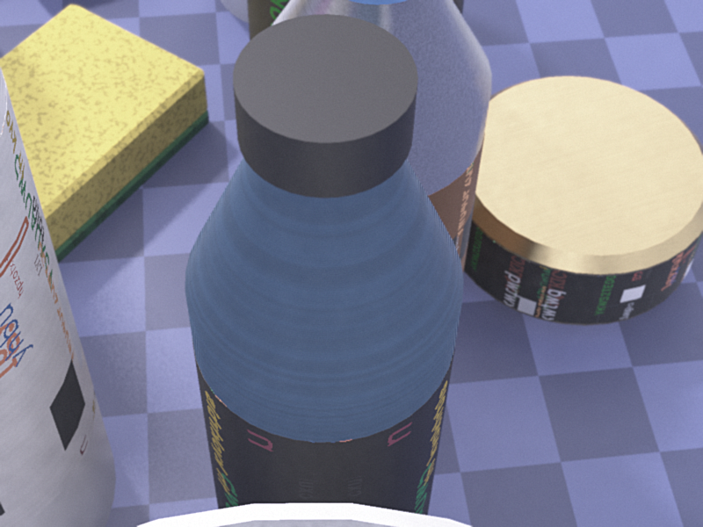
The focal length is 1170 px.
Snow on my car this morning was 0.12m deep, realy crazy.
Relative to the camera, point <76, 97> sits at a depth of 0.399m.
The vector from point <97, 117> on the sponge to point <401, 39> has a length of 0.162m.
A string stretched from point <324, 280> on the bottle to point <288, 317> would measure 0.01m.
